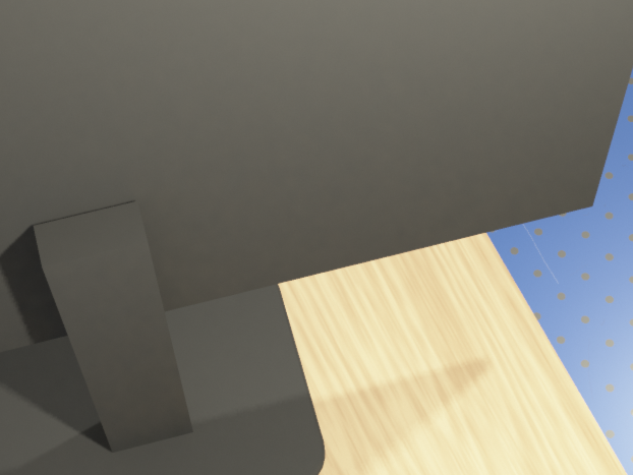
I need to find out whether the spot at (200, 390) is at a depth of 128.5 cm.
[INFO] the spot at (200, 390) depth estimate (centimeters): 105
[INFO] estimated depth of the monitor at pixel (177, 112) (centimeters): 75.1
